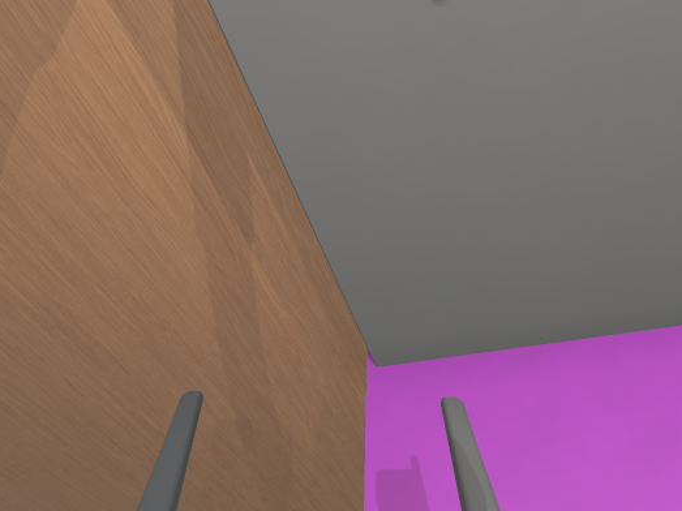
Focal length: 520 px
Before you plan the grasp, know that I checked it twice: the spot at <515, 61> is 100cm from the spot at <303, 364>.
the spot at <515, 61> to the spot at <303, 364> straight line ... 100cm
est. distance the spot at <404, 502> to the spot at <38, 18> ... 73.7cm
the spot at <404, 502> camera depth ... 32.7cm
